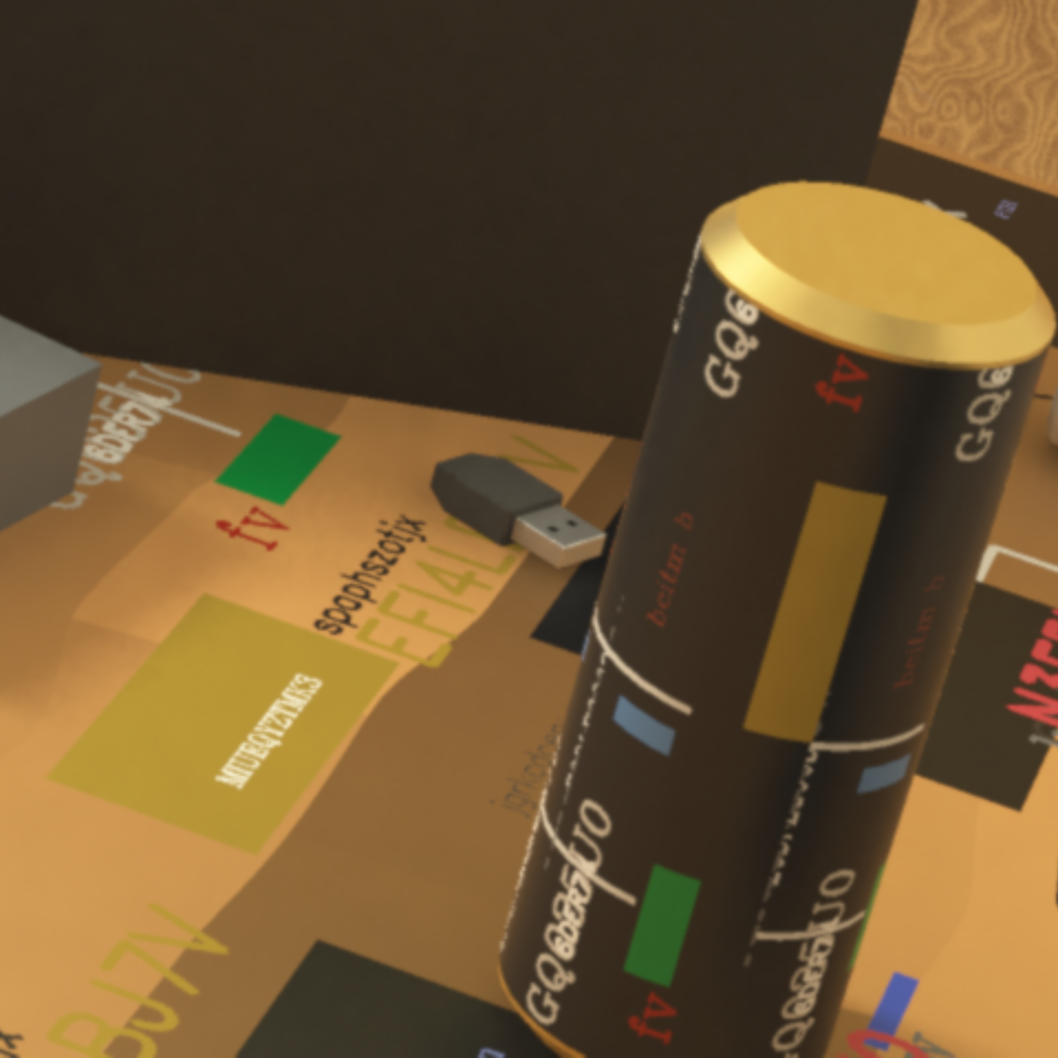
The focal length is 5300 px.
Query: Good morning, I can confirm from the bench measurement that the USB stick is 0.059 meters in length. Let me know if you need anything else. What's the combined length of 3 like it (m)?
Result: 0.177 meters
